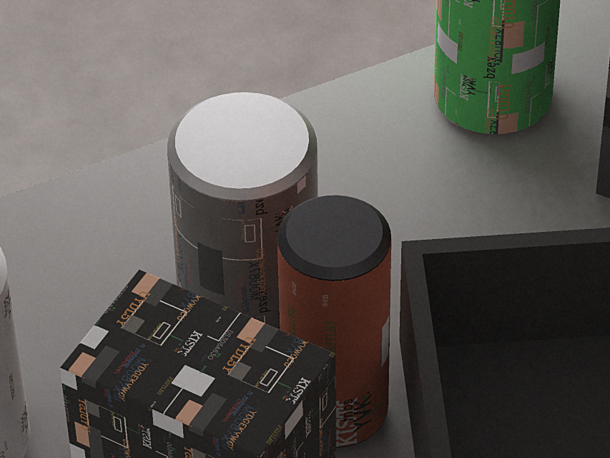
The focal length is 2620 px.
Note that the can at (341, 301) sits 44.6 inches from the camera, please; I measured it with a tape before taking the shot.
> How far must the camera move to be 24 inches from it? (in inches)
20.6 inches
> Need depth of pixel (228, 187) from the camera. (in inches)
roughly 46.6 inches
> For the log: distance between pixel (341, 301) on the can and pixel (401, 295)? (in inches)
roughly 3.9 inches
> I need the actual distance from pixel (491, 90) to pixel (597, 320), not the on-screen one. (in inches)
roughly 5.6 inches
